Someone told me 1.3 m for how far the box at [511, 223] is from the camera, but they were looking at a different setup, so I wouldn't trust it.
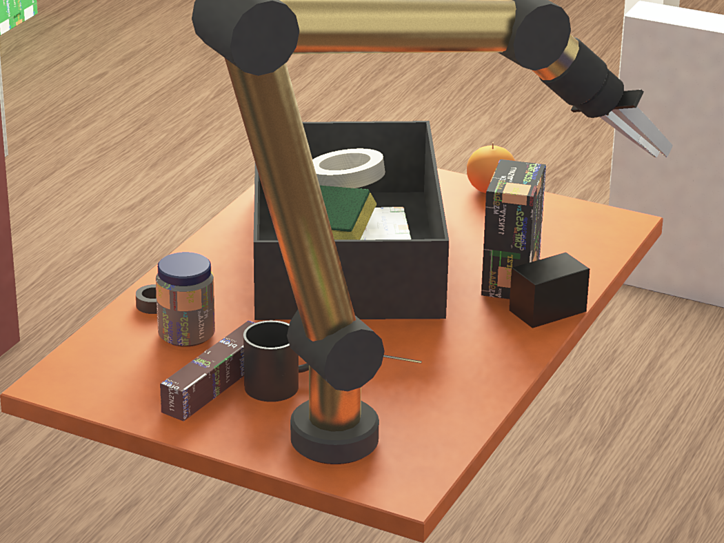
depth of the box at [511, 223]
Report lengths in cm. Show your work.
Real span ≈ 18.9 cm
Endpoints: (508, 299), (517, 162)
Span in the image = √((517 - 508)² + (299 - 162)²) = 137 px
Focal length ≈ 1950 px
Depth = focal length · real span / span in the image = 1950 · 18.9 / 137 = 269.0 cm
